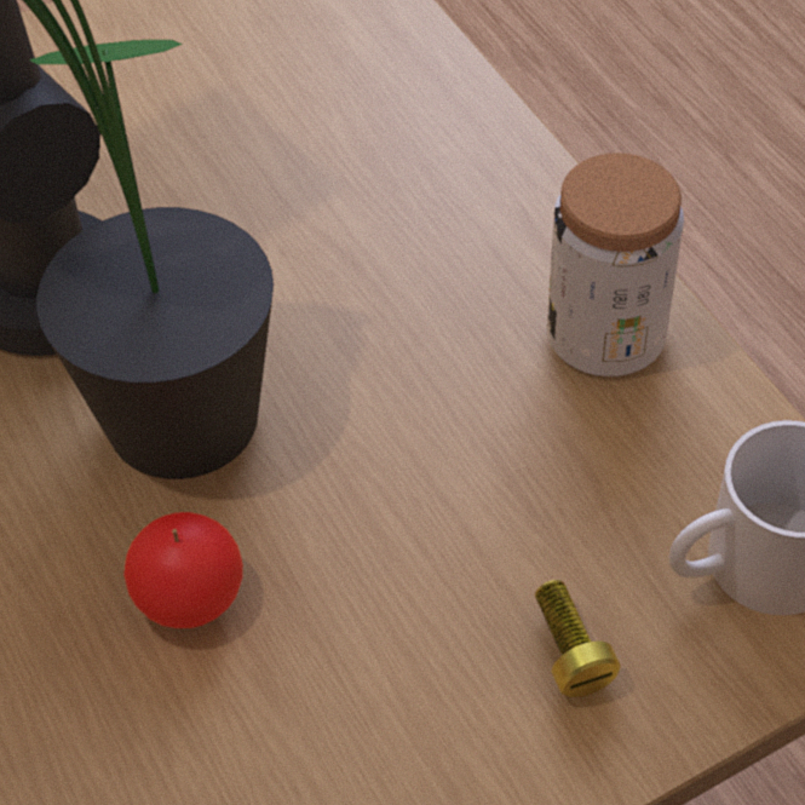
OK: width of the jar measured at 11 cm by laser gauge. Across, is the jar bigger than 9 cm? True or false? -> true
